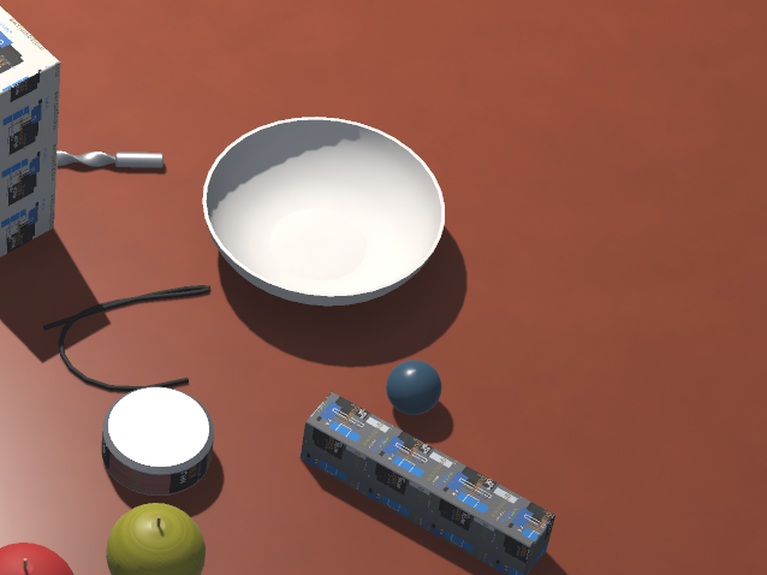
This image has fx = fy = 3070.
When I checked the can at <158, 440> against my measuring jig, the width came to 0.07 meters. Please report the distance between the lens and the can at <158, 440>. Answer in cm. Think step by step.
True span = 7.0 cm (from the question)
Opposite edges: (103, 437), (212, 444)
Apparent span = sqrt((212 - 103)**2 + (444 - 437)**2) = 109 px
Depth = focal length * true span / apparent span = 3070 * 7.0 / 109 = 197.2 cm
